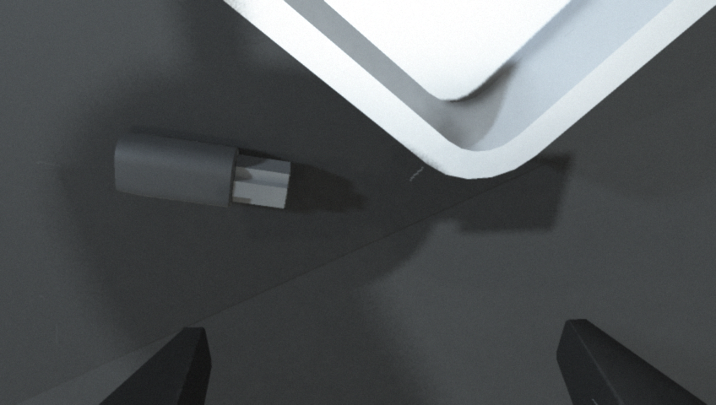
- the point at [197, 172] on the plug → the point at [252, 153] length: 2 centimeters
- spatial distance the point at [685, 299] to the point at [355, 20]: 16 centimeters
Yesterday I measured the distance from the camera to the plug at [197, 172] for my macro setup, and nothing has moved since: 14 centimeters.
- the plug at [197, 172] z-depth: 14 centimeters
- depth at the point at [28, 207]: 16 centimeters
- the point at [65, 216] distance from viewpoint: 16 centimeters
